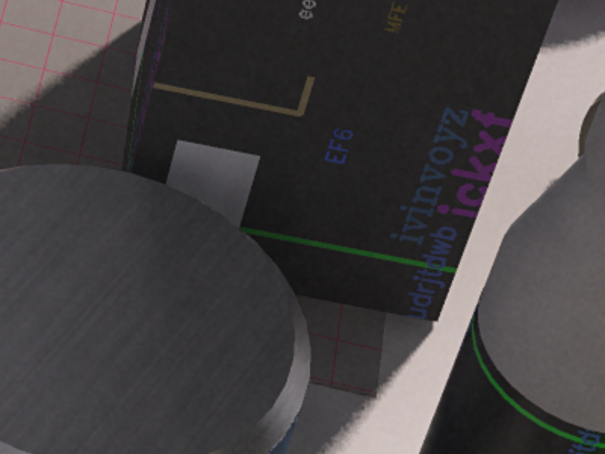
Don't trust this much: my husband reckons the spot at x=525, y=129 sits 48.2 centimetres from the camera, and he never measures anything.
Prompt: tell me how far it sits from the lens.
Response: around 64.2 centimetres

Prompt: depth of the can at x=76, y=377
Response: around 51 centimetres

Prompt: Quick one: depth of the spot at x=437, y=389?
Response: around 57.8 centimetres

